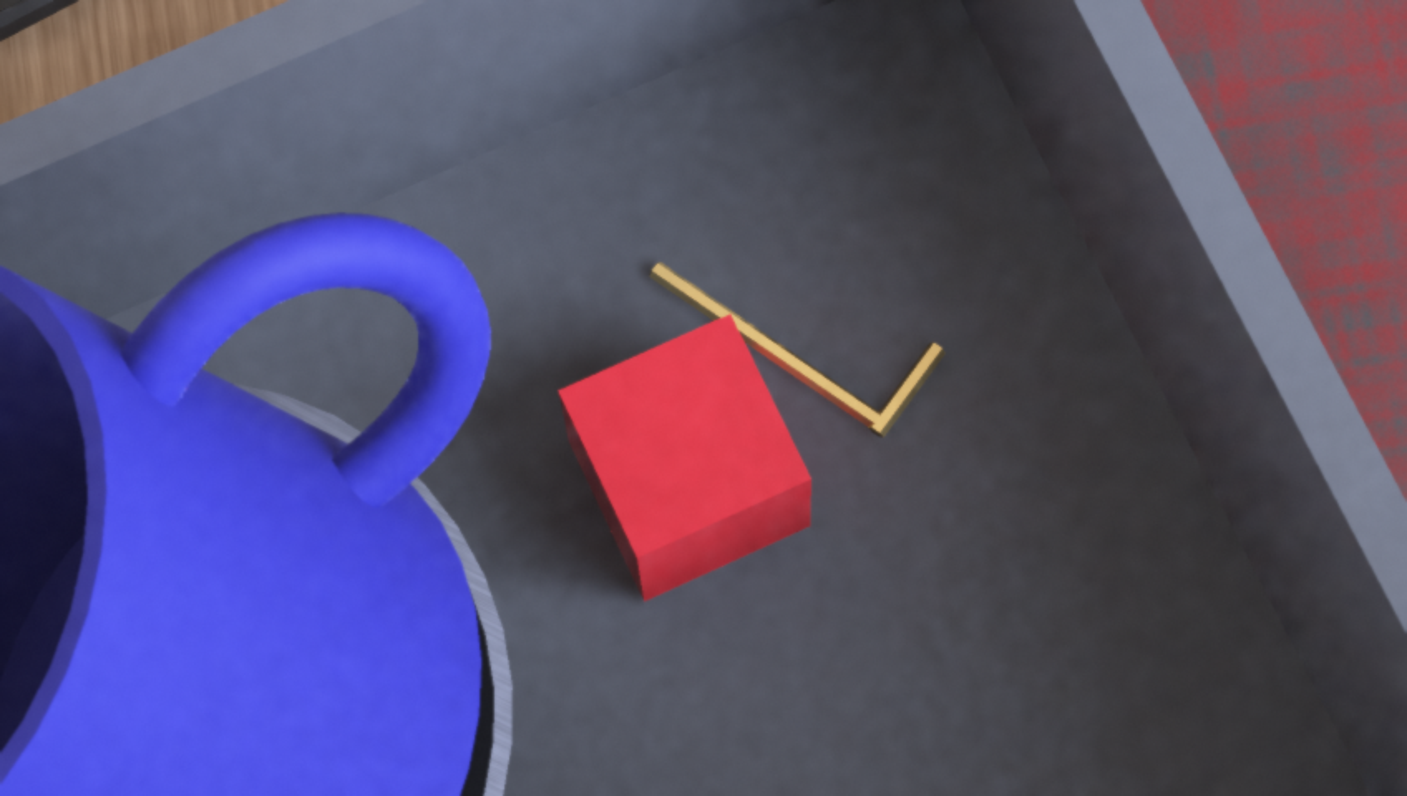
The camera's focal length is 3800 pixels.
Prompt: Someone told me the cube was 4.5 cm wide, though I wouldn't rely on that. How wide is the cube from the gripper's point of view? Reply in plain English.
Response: Something like 3.3 cm.

